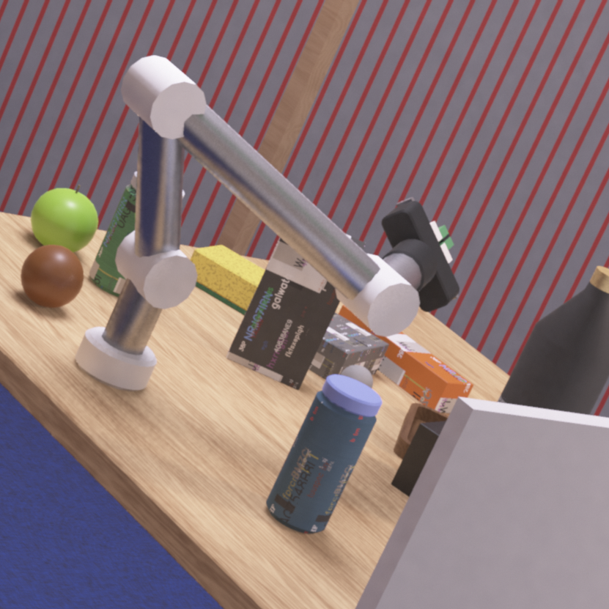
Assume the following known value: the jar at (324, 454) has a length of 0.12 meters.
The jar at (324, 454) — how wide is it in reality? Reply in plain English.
0.05 meters
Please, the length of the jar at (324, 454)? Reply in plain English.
I'll go with the given 0.12 meters.
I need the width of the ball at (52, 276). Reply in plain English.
0.05 meters
